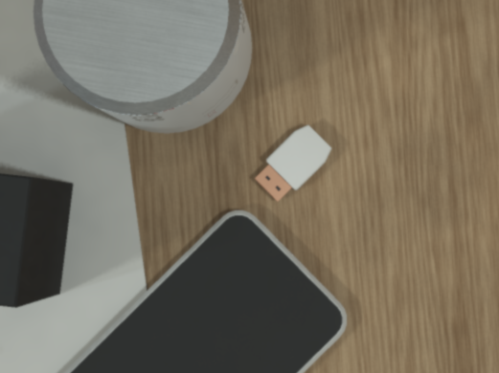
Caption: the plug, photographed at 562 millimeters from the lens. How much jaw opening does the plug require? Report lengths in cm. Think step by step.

Distance from the camera ≈ 56.2 cm (your figure)
Edge pixels: (277, 148), (308, 178)
Apparent span = √((308 - 277)² + (178 - 148)²) = 43 px
Focal length ≈ 1320 px
Real span = distance from the camera · apparent span / focal length = 56.2 · 43 / 1320 = 1.8 cm
